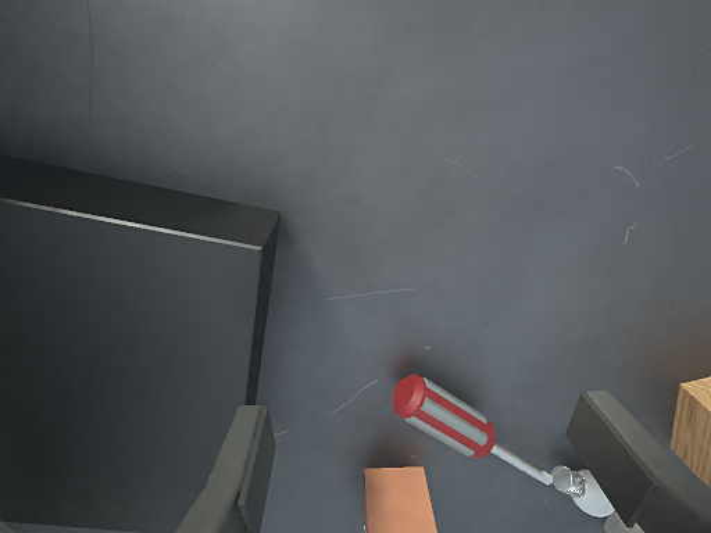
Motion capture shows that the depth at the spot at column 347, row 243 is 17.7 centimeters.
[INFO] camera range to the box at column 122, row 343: 14.7 centimeters
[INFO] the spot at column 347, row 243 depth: 17.7 centimeters
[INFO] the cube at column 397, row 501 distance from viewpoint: 24.3 centimeters
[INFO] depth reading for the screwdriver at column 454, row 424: 20.4 centimeters
